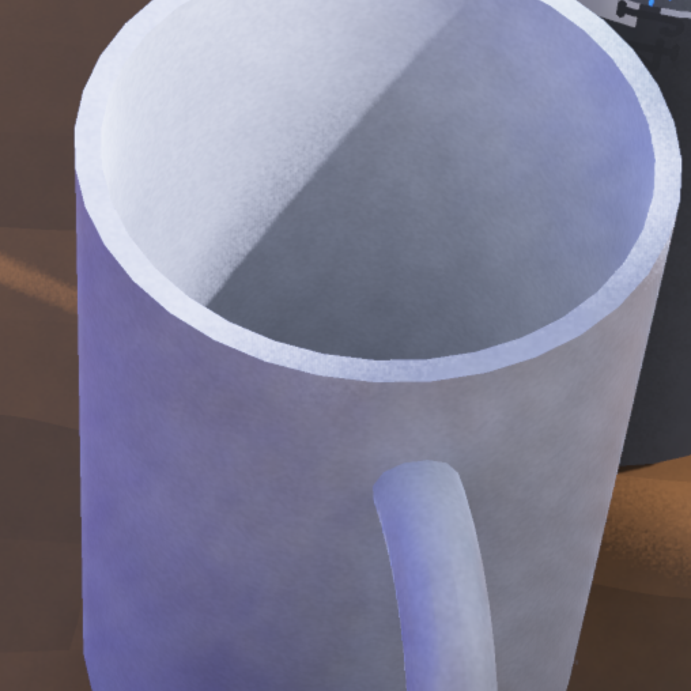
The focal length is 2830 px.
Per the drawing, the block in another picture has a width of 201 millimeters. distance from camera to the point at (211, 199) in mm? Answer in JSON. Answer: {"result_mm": 369}
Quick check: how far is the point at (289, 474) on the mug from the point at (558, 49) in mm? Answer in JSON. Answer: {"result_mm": 65}
